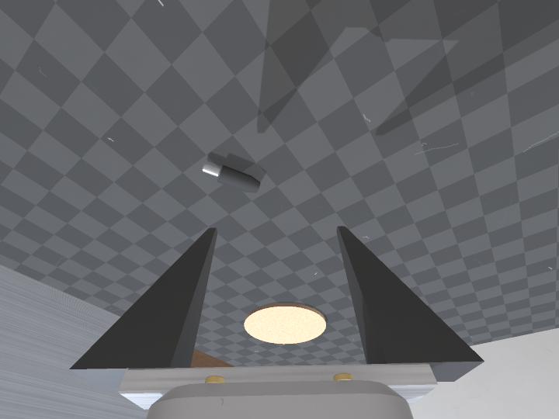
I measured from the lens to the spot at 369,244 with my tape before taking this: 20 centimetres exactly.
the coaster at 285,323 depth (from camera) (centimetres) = 28.2
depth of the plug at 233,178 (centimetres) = 14.8
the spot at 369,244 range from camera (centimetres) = 20
